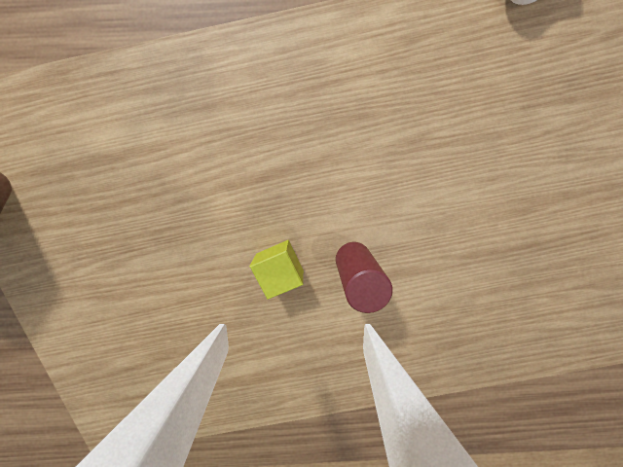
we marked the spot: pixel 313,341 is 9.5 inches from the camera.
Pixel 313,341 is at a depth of 9.5 inches.
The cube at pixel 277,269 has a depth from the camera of 7.6 inches.
